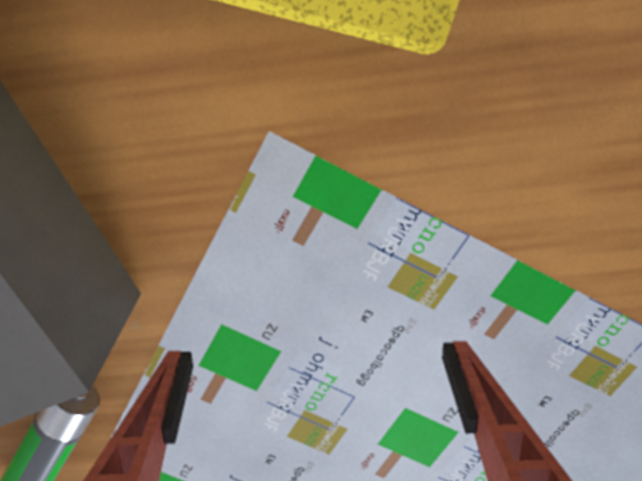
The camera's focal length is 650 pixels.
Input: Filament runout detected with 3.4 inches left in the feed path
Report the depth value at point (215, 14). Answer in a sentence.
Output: Point (215, 14) sits about 5.7 inches away.
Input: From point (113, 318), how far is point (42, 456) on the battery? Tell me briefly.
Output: Looks like 2.2 inches.
